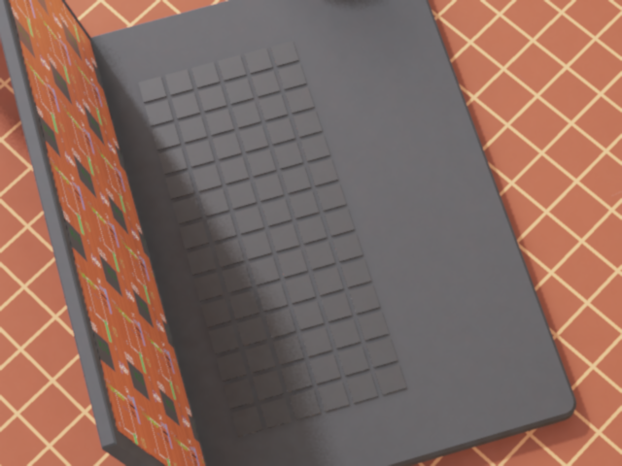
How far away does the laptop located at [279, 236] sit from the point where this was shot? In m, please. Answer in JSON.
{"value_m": 1.059}
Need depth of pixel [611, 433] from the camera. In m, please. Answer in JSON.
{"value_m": 1.014}
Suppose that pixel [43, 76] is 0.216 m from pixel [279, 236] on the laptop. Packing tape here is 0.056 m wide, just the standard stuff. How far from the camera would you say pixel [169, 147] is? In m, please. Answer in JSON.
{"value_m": 1.089}
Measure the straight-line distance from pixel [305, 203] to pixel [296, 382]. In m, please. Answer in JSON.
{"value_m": 0.125}
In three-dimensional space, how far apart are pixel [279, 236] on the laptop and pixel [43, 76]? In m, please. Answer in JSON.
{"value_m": 0.216}
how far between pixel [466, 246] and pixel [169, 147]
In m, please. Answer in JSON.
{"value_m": 0.213}
